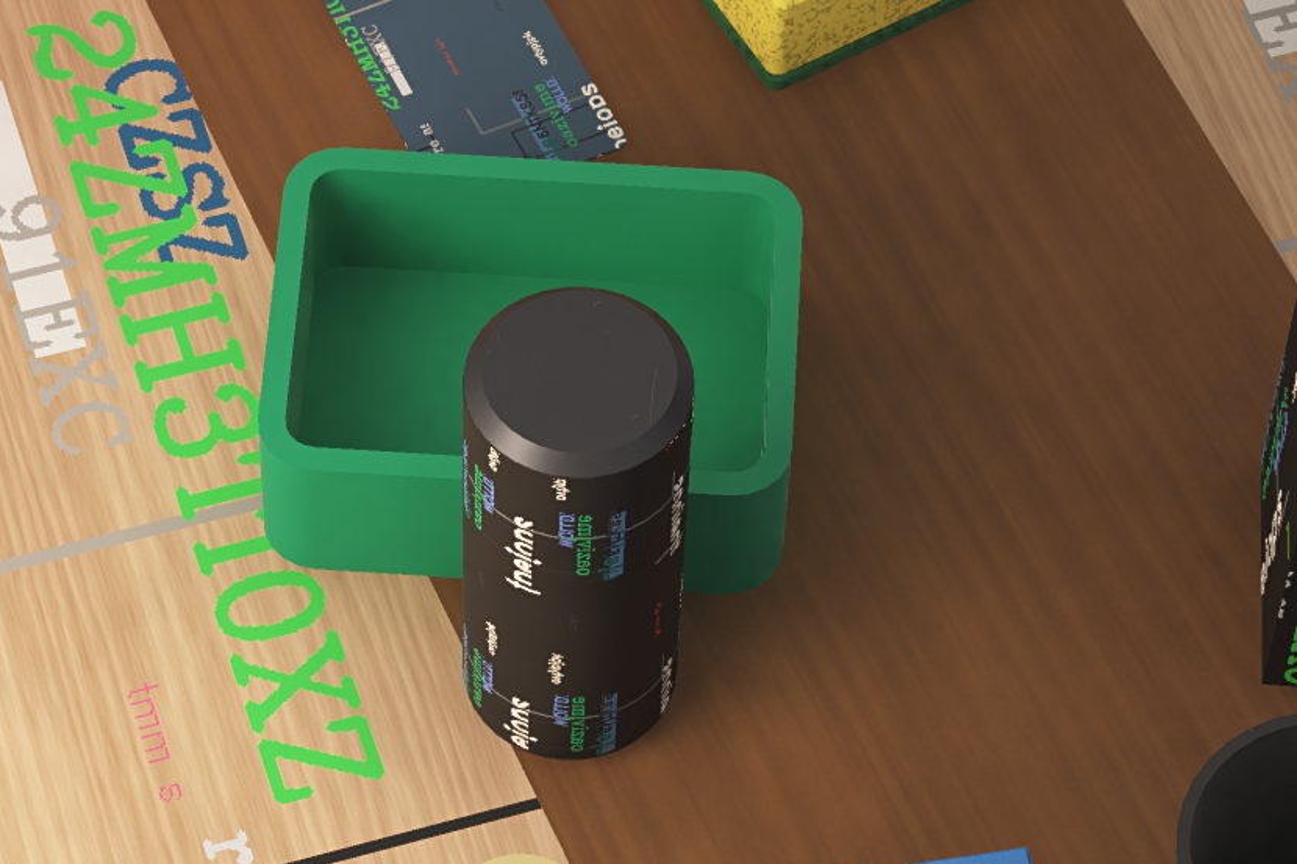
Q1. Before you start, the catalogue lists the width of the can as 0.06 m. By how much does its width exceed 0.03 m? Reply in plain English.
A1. Going by the figure you gave, it's 0.03 m.

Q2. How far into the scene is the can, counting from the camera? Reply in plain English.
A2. In camera coordinates, the can has a depth of 1.42 m.

